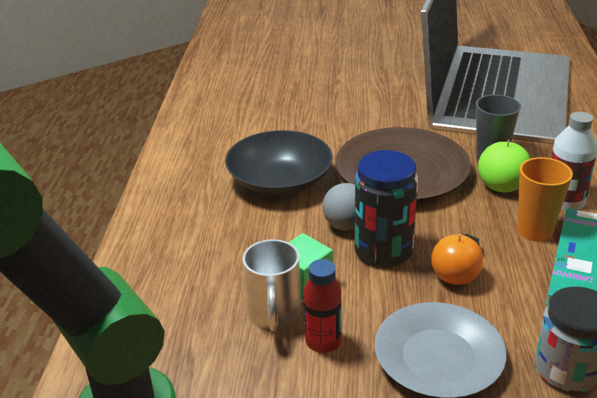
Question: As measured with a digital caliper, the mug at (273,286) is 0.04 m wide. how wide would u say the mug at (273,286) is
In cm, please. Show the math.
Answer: Physical span = 4.0 cm (from the question)
There's nothing to calculate: the width is 4.0 cm.
